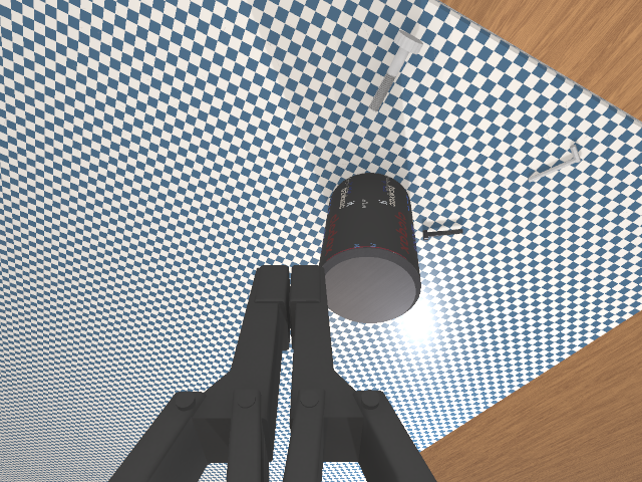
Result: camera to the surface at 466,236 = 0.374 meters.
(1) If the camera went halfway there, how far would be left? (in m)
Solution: 0.187 meters
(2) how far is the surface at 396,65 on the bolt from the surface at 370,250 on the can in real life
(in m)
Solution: 0.13 meters
